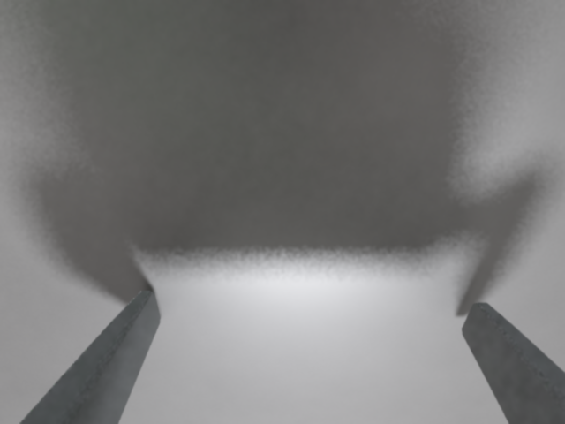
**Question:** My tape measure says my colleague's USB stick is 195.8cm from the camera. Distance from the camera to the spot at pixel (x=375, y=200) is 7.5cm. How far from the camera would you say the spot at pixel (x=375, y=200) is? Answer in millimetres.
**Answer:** 75 millimeters, going by the figure you gave.

